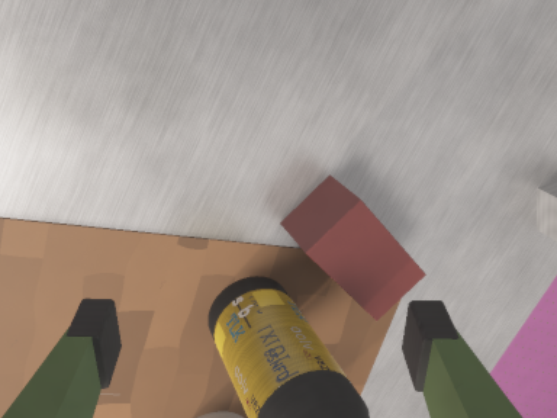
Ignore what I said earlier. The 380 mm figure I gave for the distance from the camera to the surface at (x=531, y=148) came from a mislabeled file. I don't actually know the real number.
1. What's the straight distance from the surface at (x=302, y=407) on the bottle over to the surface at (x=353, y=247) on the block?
98 mm
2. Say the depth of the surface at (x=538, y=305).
1810 mm
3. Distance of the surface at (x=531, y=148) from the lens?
400 mm
